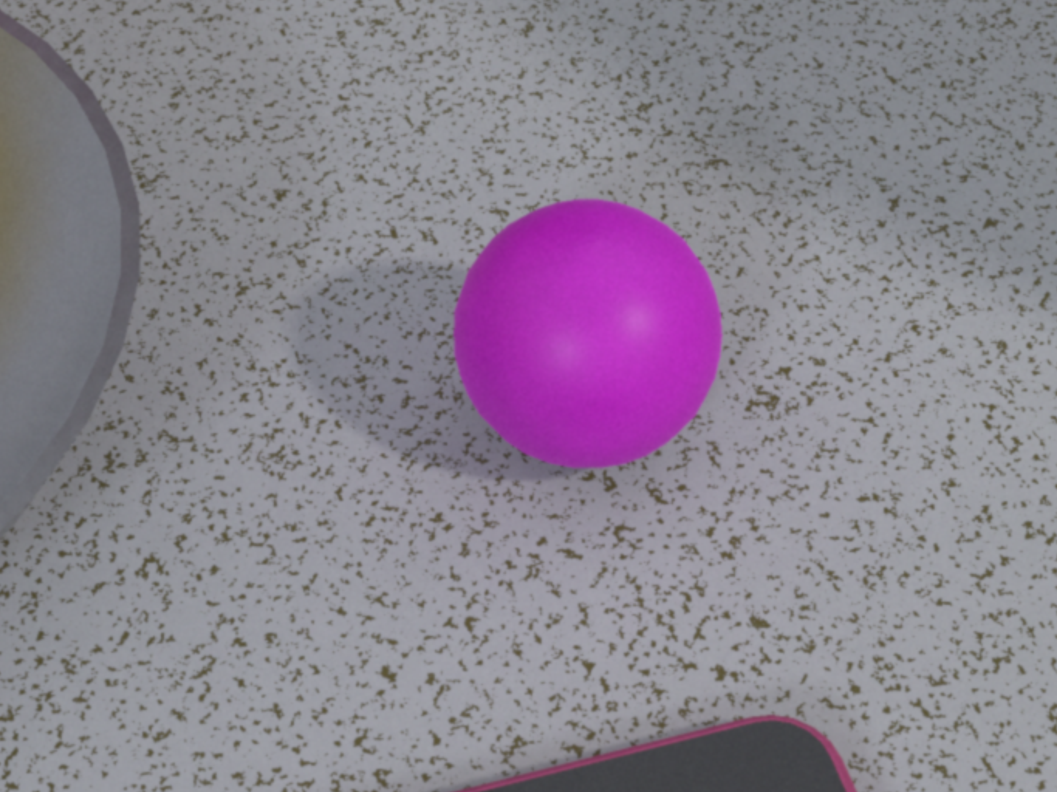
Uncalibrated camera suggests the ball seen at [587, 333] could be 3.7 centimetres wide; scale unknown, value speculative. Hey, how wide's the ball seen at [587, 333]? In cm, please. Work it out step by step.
Distance ≈ 35.5 cm
Edge pixels: (454, 334), (721, 334)
Size in pixels = 721 − 454 = 267 px
Focal length ≈ 2290 px
Physical size = distance × size in pixels ÷ focal length = 35.5 × 267 ÷ 2290 = 4.1 cm
